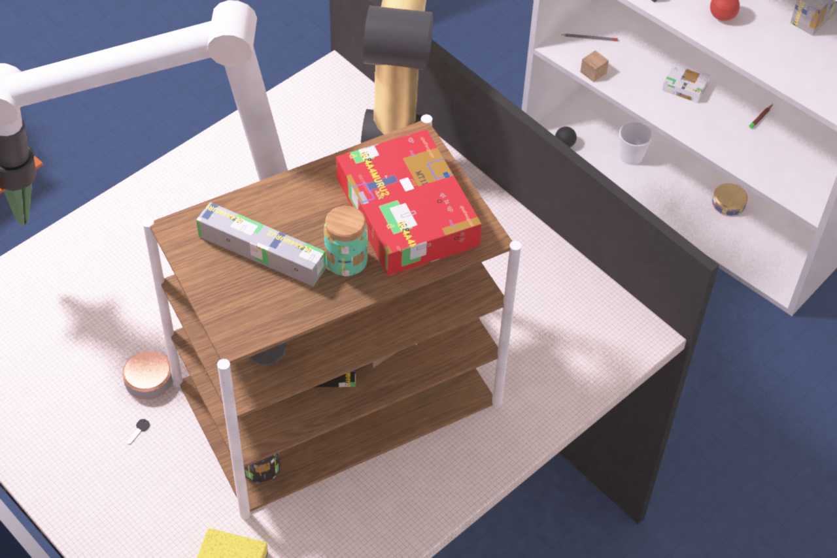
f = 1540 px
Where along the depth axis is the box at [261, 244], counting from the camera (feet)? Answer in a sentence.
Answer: The depth of the box at [261, 244] is 7.5 ft.
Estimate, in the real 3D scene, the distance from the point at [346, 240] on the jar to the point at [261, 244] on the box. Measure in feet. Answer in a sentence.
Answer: The vector from the point at [346, 240] on the jar to the point at [261, 244] on the box has a length of 0.5 ft.
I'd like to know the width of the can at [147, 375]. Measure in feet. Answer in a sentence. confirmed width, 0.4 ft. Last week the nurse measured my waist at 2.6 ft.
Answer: The can at [147, 375] measures 0.4 ft across.
